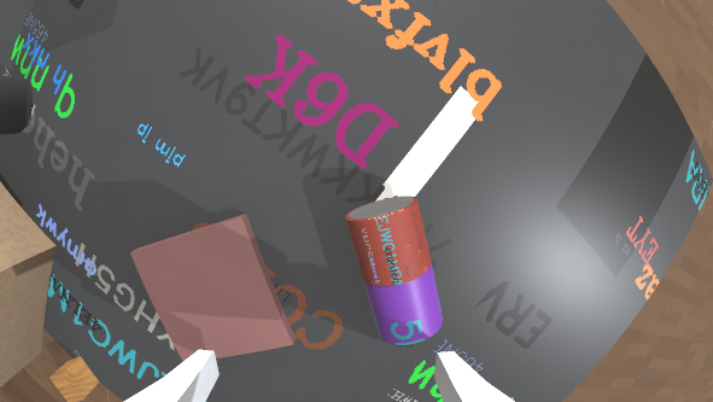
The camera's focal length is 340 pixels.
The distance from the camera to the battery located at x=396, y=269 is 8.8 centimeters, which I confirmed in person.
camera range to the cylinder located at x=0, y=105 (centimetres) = 7.5
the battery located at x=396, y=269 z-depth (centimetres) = 8.8
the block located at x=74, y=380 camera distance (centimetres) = 10.5
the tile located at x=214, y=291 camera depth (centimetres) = 10.5
